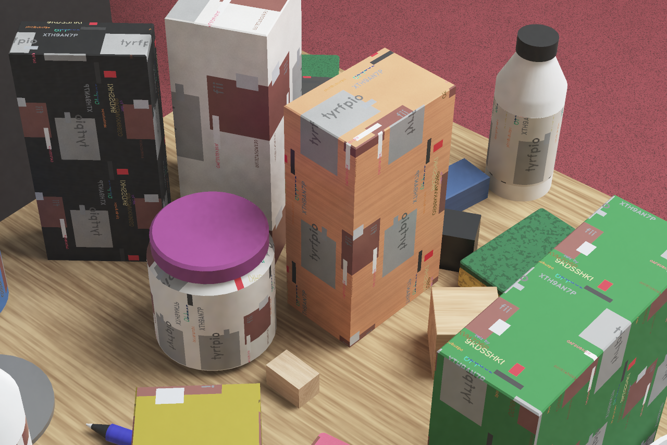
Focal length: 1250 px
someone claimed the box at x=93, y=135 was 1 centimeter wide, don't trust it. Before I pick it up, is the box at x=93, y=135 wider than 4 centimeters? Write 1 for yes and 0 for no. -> 1
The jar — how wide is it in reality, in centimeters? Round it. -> 8 centimeters
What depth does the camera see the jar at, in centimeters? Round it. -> 78 centimeters
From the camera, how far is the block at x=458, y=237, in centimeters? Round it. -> 89 centimeters
